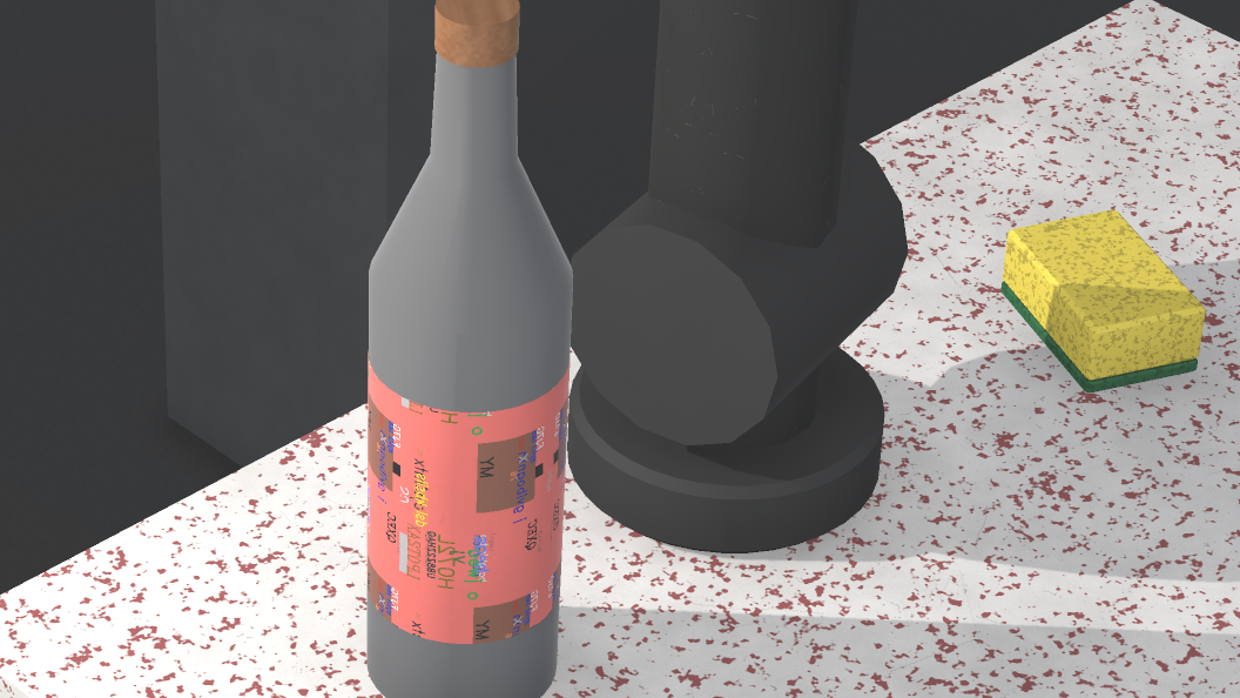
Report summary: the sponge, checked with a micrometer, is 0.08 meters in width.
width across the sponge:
0.08 meters
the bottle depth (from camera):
1.84 meters
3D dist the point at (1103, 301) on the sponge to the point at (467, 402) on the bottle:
0.5 meters
